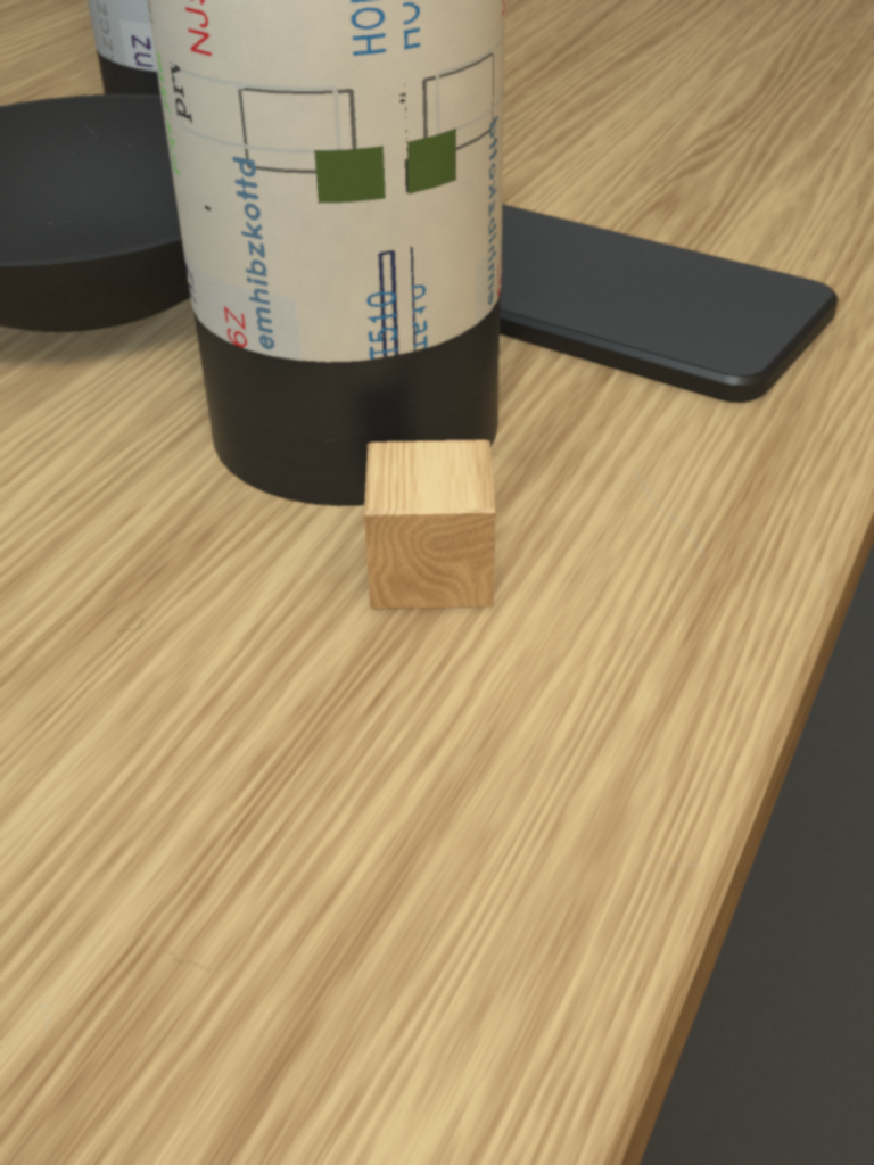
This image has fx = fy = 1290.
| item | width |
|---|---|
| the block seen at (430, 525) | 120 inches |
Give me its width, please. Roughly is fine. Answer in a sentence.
That 120 inches doesn't fit this picture. I'd estimate 1 inch.
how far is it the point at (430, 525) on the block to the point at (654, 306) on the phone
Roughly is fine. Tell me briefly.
Close to 6 inches.
